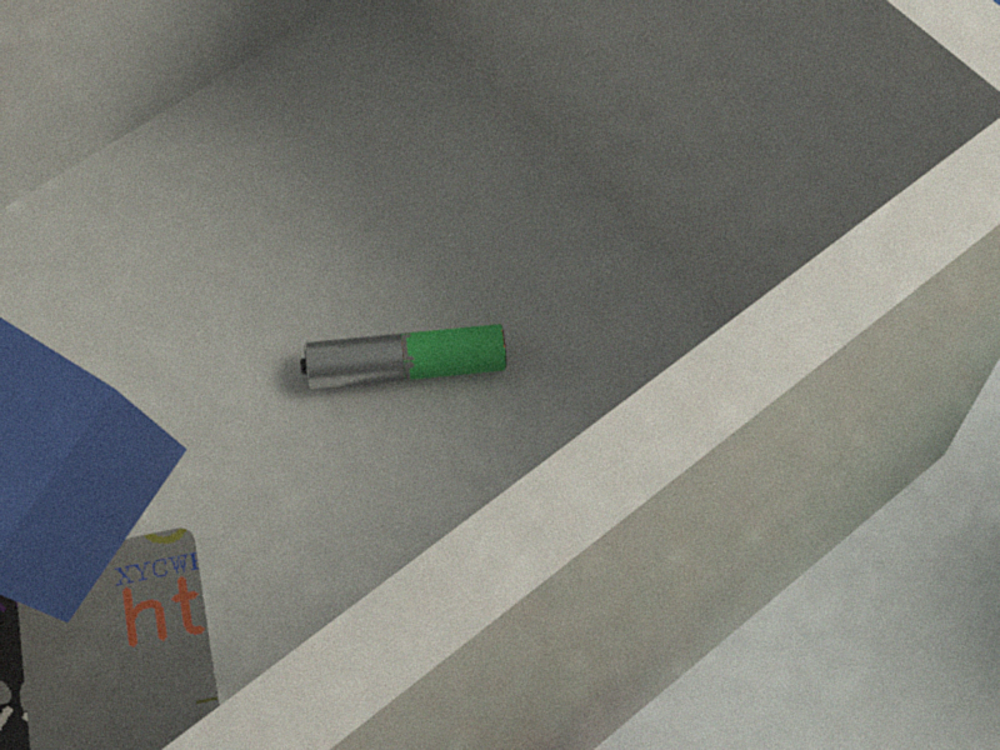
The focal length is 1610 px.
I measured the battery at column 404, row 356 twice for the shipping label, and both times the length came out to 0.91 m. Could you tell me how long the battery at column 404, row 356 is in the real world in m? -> It looks closer to 0.045 m, so I'd double-check that 0.91 m.
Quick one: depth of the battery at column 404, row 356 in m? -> 0.352 m
